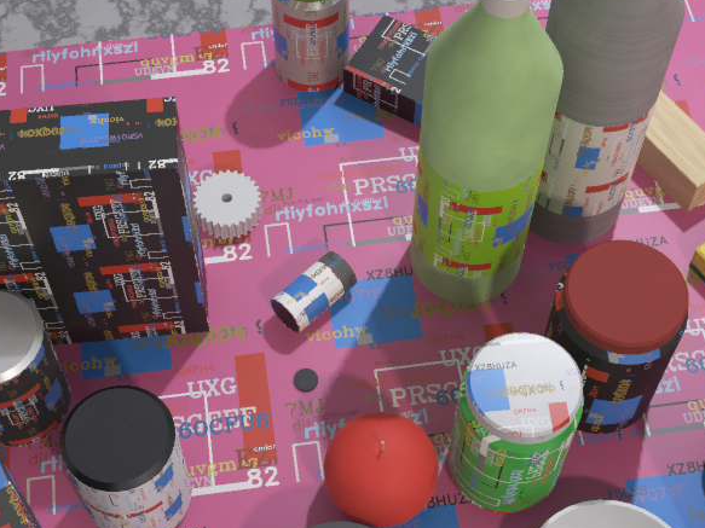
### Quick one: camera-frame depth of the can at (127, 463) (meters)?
0.82 m

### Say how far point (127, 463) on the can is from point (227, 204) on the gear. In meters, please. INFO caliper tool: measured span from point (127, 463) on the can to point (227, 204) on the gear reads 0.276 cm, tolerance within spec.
That 0.276 cm doesn't fit this picture. I'd estimate 0.276 m.

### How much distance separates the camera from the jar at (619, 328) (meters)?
0.839 m

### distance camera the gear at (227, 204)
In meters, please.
1.03 m

